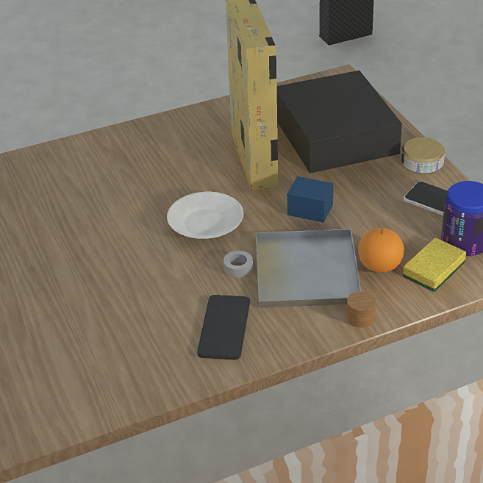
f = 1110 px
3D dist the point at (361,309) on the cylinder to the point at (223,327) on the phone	0.23 meters
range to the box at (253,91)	2.01 meters
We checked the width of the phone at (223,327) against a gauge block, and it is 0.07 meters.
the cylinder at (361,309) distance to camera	1.84 meters
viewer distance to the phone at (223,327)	1.85 meters
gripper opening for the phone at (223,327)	0.07 meters
